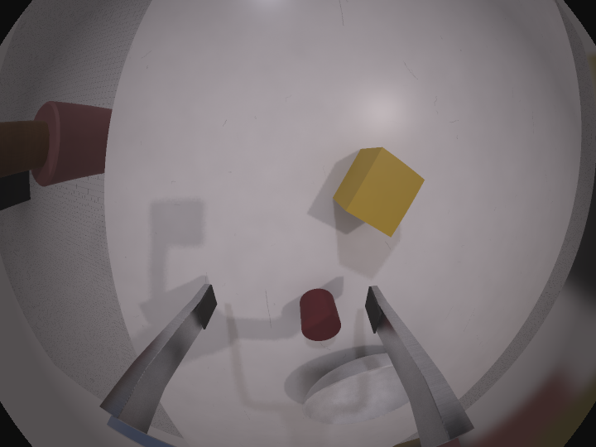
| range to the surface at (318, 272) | 6.3 inches |
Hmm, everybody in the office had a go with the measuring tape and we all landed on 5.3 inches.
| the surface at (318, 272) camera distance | 5.3 inches |
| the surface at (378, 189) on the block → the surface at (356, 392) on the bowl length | 8.8 inches |
